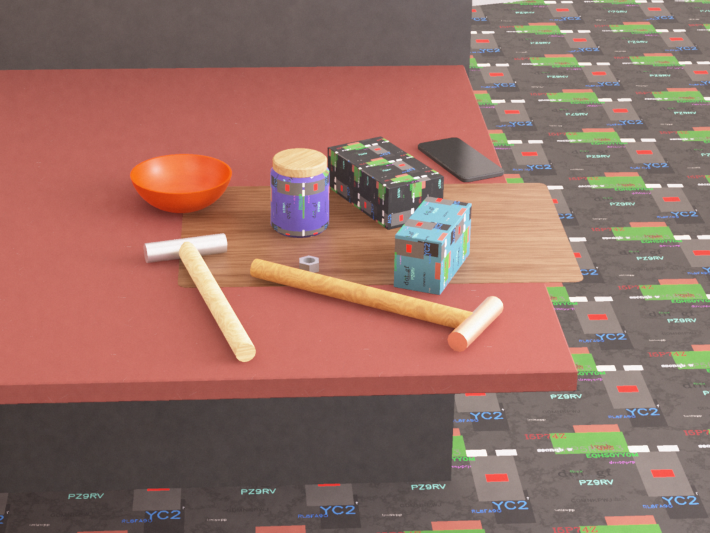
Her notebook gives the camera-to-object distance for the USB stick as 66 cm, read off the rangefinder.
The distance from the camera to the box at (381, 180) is 242 cm.
